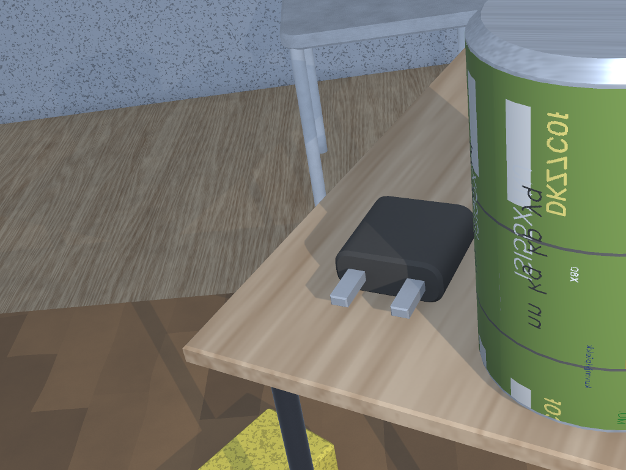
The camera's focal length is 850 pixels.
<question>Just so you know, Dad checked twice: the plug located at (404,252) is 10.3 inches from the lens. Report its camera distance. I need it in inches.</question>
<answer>10.3 inches</answer>
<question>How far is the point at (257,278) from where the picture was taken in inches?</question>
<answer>11.3 inches</answer>
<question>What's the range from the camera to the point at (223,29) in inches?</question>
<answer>89 inches</answer>
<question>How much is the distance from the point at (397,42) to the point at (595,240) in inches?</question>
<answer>85.6 inches</answer>
